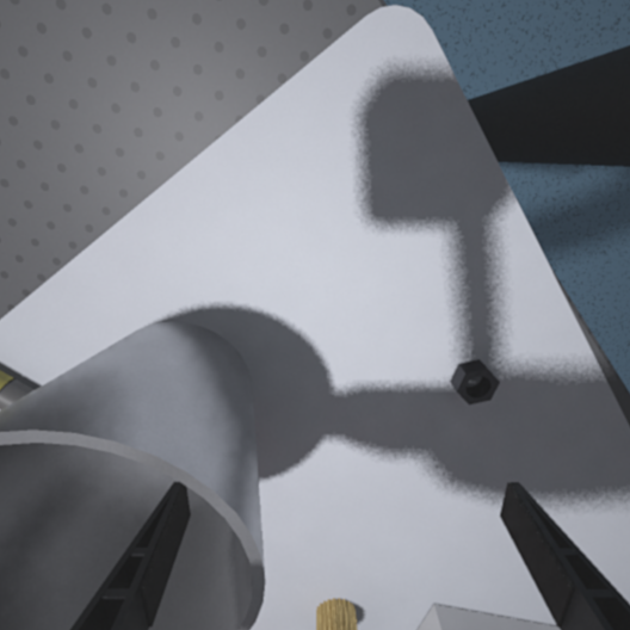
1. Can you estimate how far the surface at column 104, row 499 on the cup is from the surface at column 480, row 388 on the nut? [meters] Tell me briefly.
Around 0.157 m, point to point.
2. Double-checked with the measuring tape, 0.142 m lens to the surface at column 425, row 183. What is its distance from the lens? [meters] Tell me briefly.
The depth is 0.142 m.
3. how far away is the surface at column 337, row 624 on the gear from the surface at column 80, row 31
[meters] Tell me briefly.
It comes to 0.287 m.
